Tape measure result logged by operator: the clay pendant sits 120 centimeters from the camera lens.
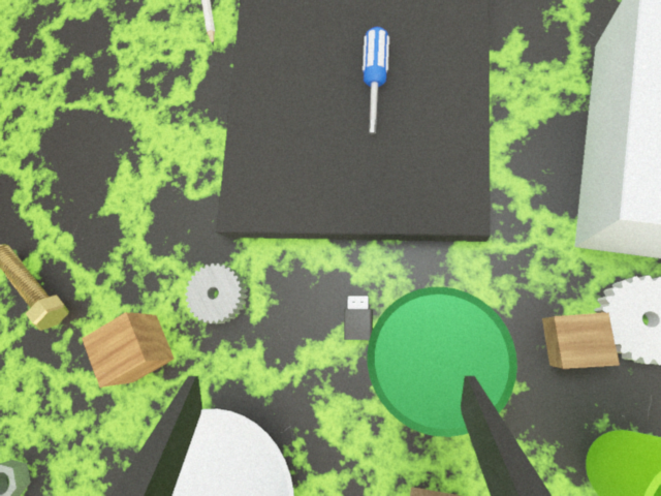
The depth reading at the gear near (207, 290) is 35.1 centimeters.
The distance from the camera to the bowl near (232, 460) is 33.2 centimeters.
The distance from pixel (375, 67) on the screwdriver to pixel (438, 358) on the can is 21.7 centimeters.
